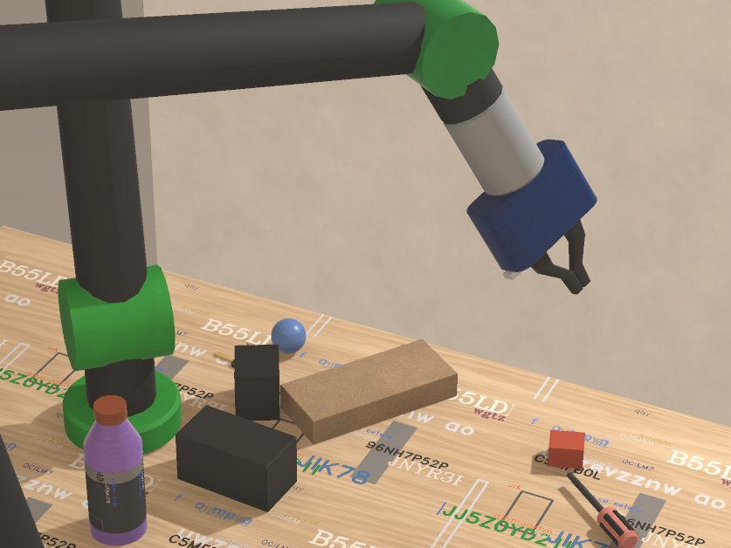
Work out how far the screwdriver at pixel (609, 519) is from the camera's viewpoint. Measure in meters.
1.99
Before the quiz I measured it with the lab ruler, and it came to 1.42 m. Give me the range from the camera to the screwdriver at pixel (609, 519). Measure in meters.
1.42
